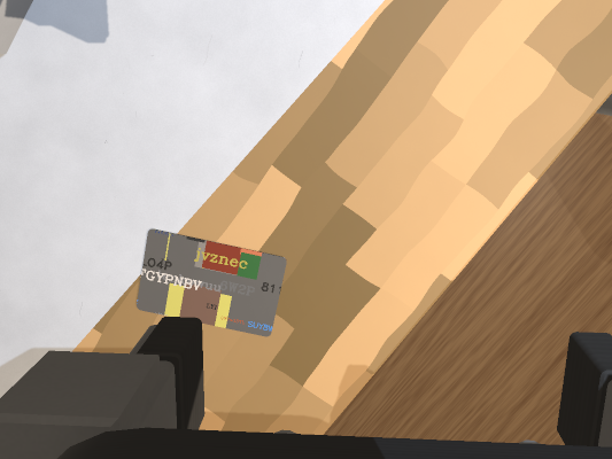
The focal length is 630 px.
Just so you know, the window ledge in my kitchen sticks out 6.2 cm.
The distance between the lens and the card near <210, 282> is 39.1 cm.
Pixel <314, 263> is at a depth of 38.6 cm.
